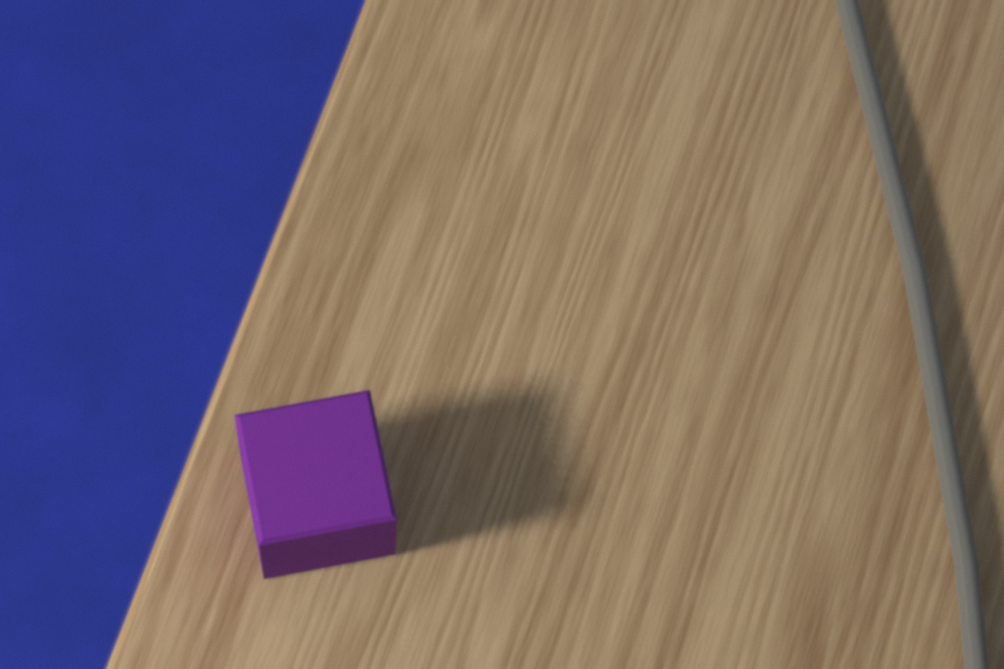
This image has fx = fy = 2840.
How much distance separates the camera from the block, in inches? About 24.4 inches
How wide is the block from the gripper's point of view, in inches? About 1.2 inches
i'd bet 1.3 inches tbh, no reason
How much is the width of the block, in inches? About 1.2 inches
